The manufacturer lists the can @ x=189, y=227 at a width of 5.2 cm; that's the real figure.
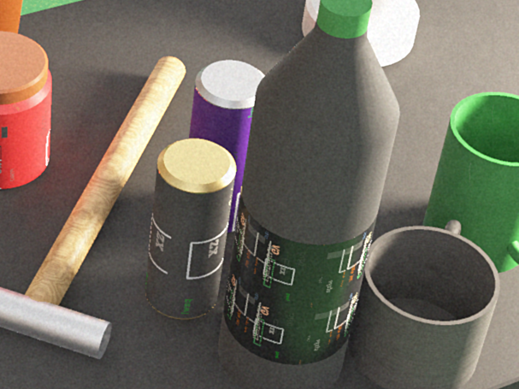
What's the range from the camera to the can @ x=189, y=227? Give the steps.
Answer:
Physical span: about 5.2 cm (as stated)
Opposite edges: (151, 224), (226, 233)
Span in the image = sqrt((226 - 151)^2 + (233 - 224)^2) = 76 px
Focal length: about 1570 px
Distance = focal length * physical span / span in the image = 1570 * 5.2 / 76 = 107.4 cm
